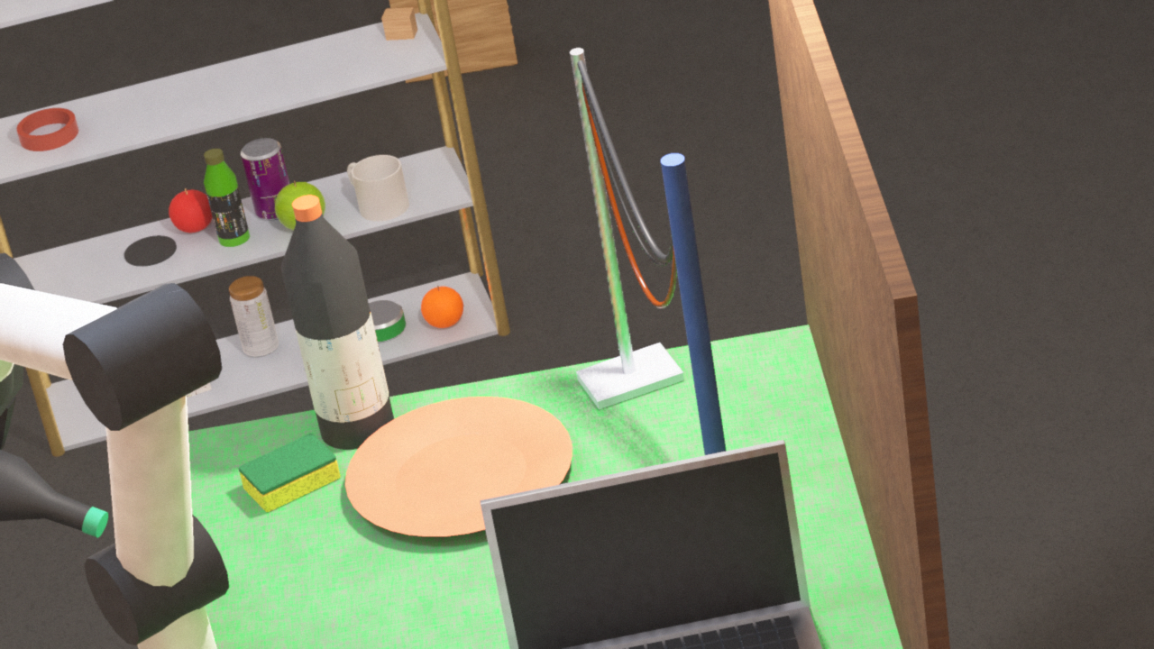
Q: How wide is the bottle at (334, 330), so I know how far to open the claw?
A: 0.09m
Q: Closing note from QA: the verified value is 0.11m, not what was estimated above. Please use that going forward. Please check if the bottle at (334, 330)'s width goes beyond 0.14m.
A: nope
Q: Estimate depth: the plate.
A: 4.18m
